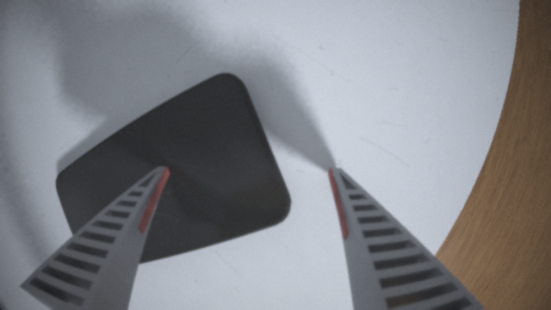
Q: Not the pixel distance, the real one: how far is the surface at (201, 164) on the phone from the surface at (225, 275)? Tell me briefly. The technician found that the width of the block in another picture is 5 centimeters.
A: approx 6 centimeters
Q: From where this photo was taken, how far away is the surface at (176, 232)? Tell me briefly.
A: About 10.7 centimeters.
